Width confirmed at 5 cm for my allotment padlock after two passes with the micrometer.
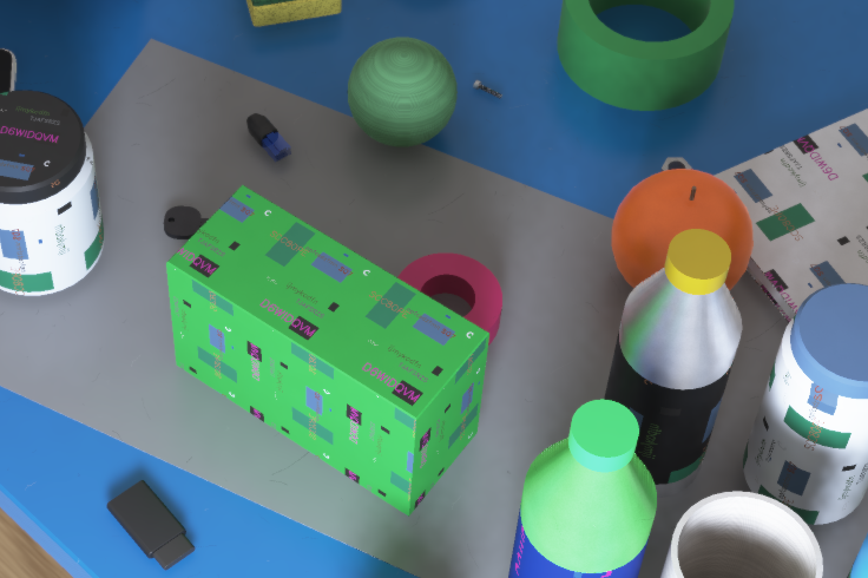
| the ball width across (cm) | 6.5 |
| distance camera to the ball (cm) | 119.5 |
